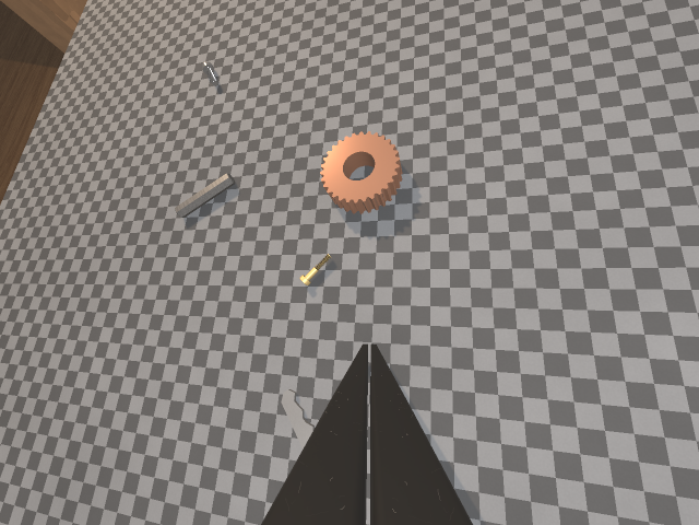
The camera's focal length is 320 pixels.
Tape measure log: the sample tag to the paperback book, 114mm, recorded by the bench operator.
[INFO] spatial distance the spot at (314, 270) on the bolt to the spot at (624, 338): 128mm
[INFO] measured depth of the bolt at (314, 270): 156mm
